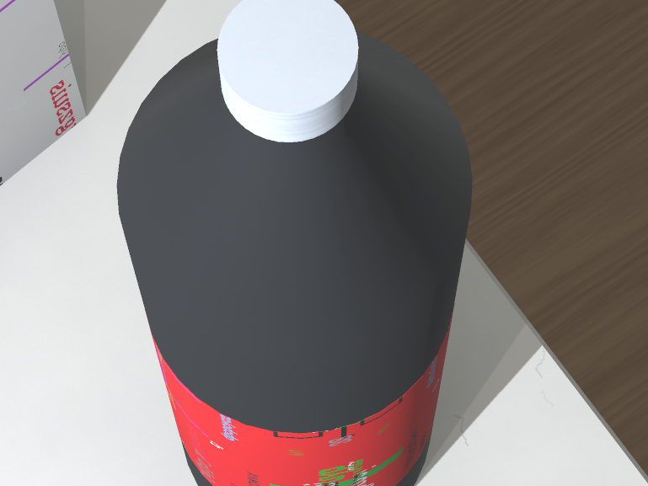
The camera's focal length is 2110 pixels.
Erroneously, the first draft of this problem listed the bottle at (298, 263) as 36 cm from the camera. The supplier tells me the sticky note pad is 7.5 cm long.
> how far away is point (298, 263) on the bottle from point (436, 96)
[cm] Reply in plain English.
As the crow flies, point (298, 263) on the bottle to point (436, 96) is 6.3 cm.
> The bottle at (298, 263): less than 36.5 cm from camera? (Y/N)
N
